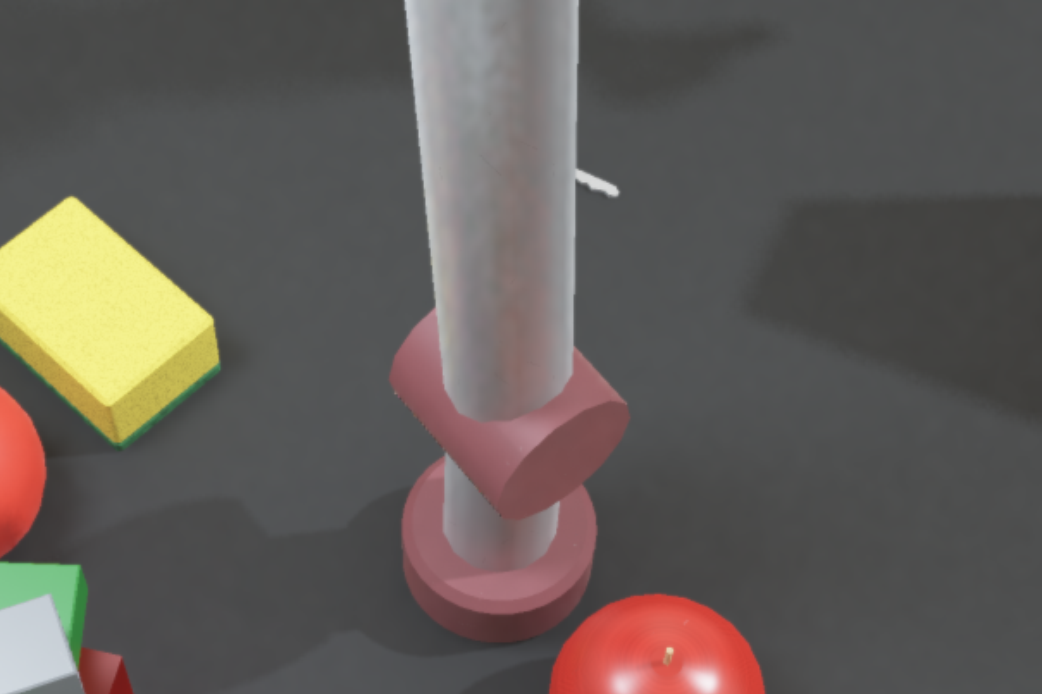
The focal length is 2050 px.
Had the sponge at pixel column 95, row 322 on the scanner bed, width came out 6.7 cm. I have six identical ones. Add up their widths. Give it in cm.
40.2 cm.
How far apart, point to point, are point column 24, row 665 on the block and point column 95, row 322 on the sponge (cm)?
24.9 cm.
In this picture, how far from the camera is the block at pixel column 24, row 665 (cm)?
63.4 cm.
